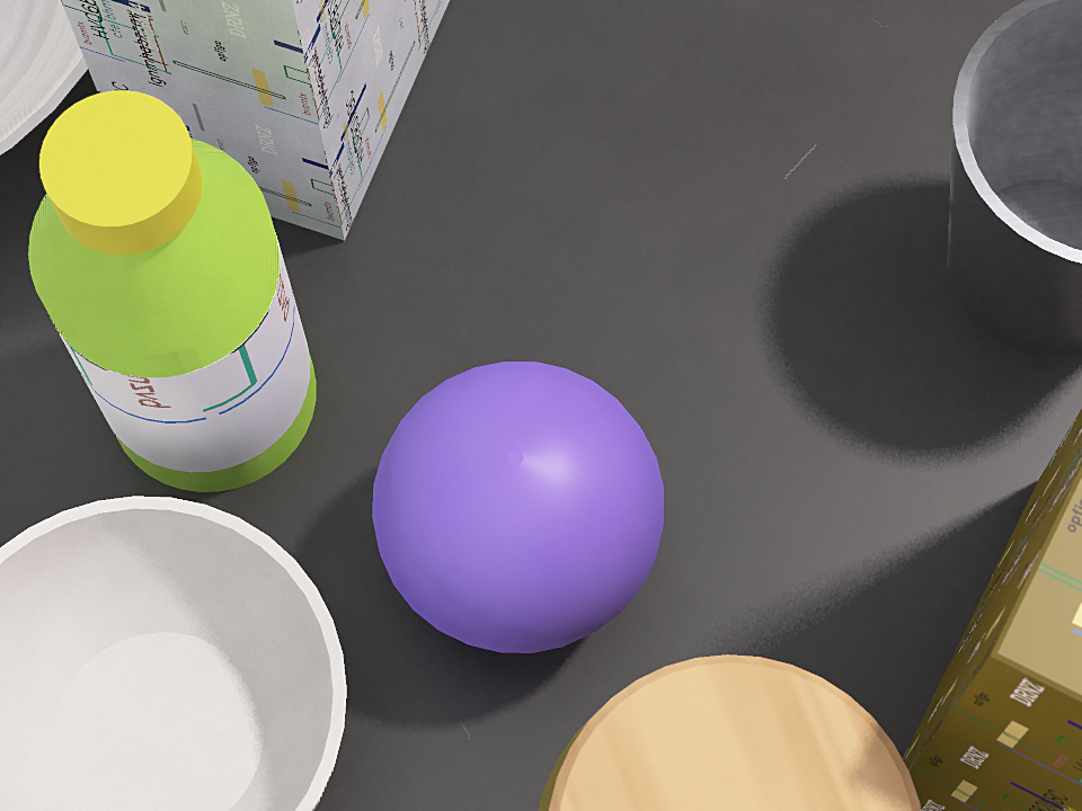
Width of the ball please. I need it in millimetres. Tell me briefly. About 65 millimeters across.
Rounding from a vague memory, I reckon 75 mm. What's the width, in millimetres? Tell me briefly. 65 millimeters, roughly.
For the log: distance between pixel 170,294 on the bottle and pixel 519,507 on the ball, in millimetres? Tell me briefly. About 86 millimeters.
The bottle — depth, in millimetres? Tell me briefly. 453 millimeters or so.
